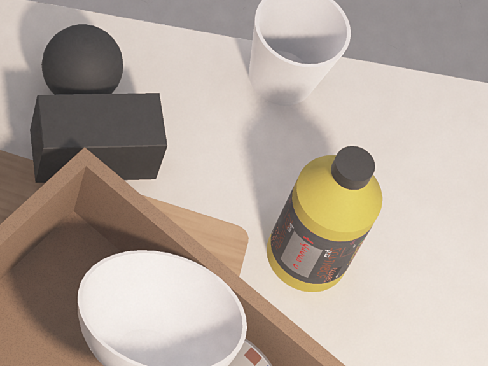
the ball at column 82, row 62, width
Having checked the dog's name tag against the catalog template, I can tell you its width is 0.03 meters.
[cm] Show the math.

Depth ≈ 140.4 cm
Edges: (42, 60), (122, 58)
Span in pixels = √((122 − 42)² + (60 − 58)²) = 80 px
Focal length ≈ 1740 px
True span = depth × span in pixels ÷ focal length = 140.4 × 80 ÷ 1740 = 6.5 cm
